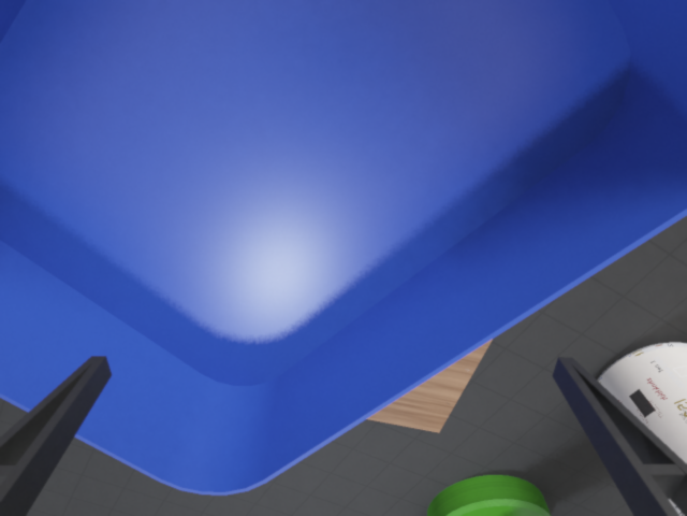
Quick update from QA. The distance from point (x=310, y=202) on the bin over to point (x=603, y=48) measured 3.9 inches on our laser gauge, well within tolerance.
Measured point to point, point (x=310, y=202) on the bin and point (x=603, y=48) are 3.9 inches apart.
